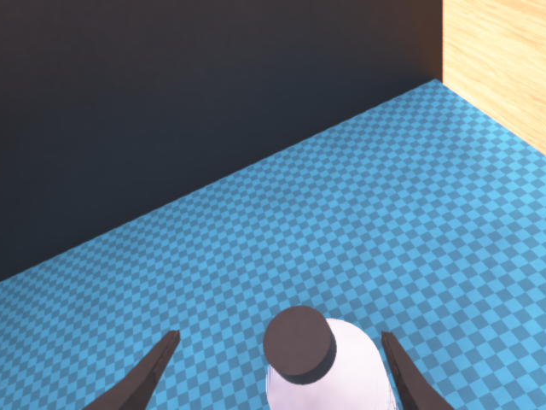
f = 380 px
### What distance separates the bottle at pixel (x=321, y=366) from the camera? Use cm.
About 15.3 cm.

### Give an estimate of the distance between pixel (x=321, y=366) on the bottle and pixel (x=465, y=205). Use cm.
About 28 cm.

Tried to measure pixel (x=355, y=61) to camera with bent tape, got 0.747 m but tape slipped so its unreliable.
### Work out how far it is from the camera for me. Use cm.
About 46.1 cm.

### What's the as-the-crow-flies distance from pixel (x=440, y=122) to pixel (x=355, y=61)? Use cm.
About 12.8 cm.

